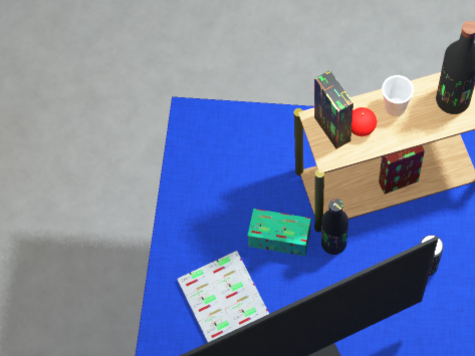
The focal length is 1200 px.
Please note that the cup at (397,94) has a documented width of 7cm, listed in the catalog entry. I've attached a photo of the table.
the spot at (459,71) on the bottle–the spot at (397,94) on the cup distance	25cm
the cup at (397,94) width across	7cm
